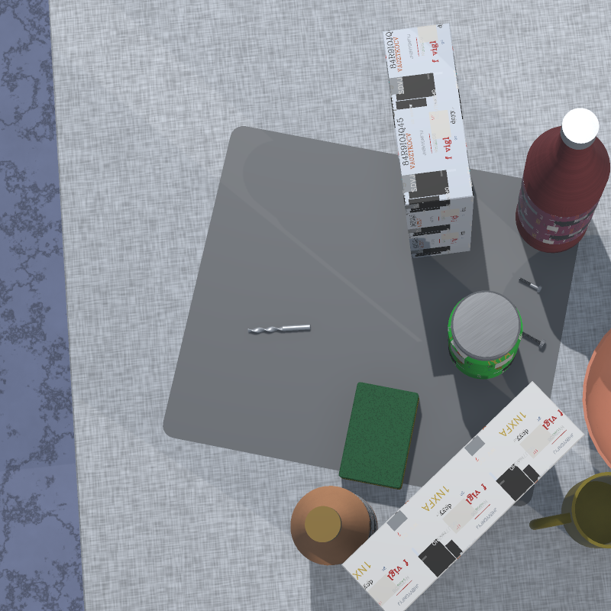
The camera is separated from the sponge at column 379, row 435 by 1292 millimetres.
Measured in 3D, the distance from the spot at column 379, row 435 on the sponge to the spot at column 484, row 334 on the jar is 166 millimetres.
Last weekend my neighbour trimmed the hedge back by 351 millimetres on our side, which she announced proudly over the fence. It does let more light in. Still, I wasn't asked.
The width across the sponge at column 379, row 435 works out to 63 millimetres.
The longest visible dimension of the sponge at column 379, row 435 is 96 millimetres.
